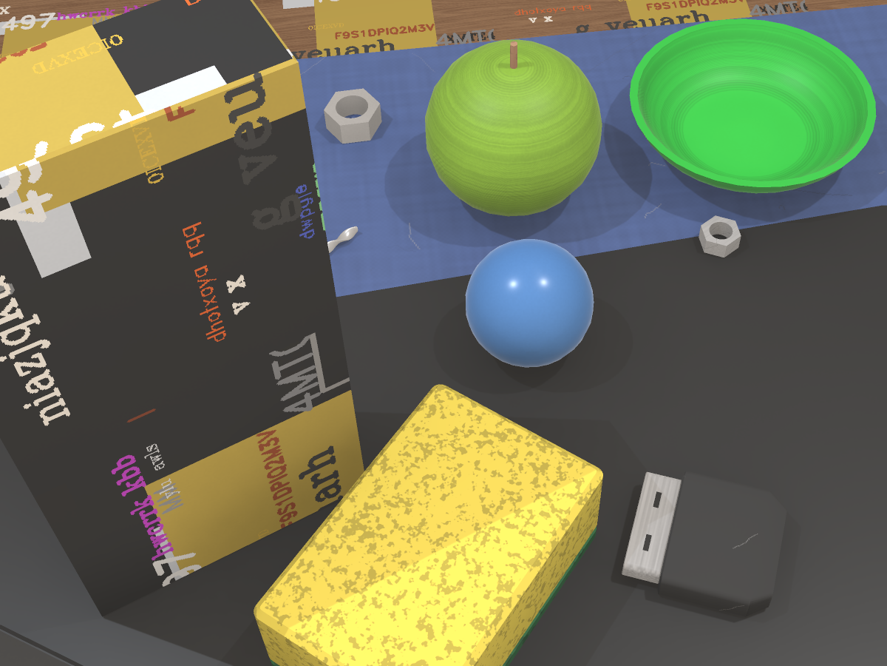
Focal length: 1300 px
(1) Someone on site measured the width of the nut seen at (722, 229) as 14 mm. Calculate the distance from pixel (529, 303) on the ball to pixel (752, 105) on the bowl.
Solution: about 154 mm
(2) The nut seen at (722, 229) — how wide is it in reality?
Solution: 14 mm
